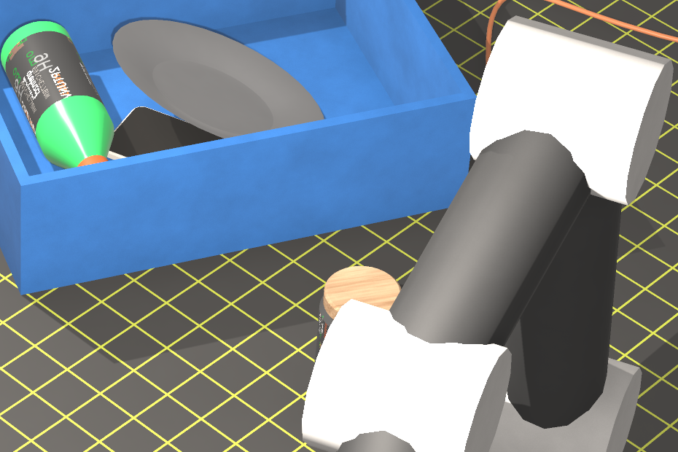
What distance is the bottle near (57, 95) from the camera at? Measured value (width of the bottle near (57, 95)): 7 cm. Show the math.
Actual size = 7.0 cm (your figure)
Opposite edges: (24, 112), (92, 81)
Size in pixels = √((92 − 24)² + (112 − 81)²) = 75 px
Focal length ≈ 3090 px
Distance = focal length × actual size / size in pixels = 3090 × 7.0 / 75 = 288.4 cm
